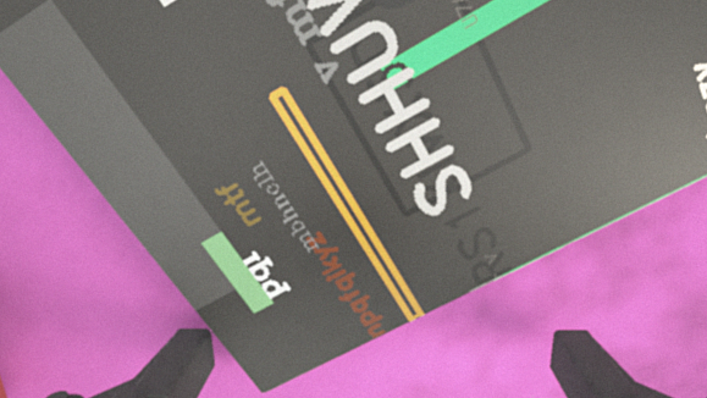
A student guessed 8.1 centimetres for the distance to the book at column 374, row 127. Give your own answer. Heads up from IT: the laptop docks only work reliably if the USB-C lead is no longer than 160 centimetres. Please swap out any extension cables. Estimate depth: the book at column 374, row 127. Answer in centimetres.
9.9 centimetres
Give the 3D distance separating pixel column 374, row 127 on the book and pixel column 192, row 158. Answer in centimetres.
4.1 centimetres
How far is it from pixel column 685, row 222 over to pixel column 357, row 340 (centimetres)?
9.4 centimetres
